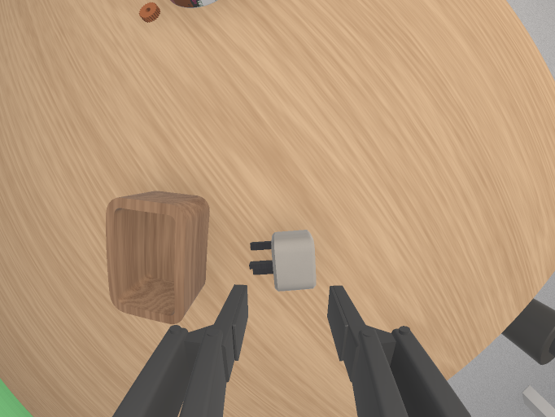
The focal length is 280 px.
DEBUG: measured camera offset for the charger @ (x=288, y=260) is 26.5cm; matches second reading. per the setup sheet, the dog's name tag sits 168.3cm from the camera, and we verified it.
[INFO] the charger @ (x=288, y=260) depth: 26.5cm.
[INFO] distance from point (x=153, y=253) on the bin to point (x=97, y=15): 36.6cm.
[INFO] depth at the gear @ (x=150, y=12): 27cm.
